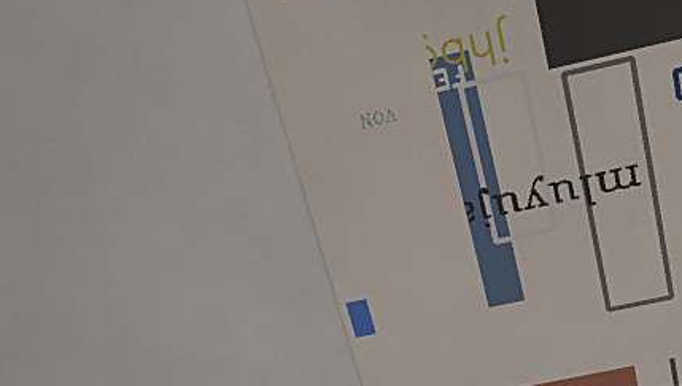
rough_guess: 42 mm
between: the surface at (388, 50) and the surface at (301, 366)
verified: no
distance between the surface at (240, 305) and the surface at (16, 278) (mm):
52
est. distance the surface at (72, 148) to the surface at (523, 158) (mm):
98
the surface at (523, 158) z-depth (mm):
206
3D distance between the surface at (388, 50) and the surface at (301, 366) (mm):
77
